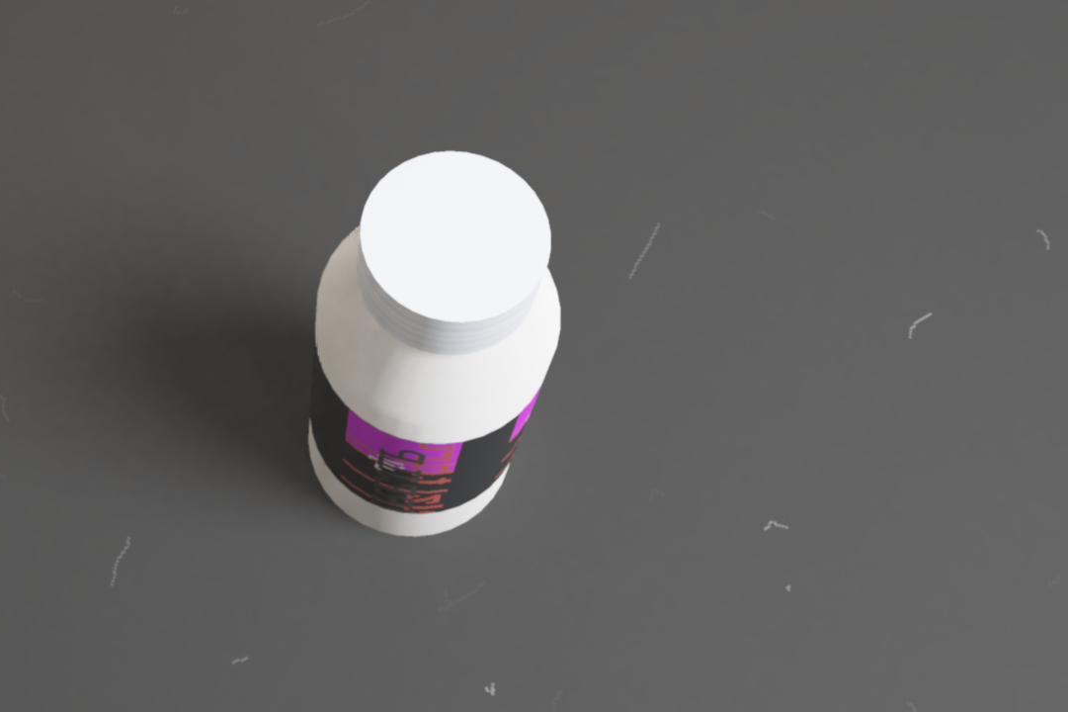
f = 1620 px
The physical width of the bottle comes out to 4.1 cm.
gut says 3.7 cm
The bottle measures 4.1 cm across.
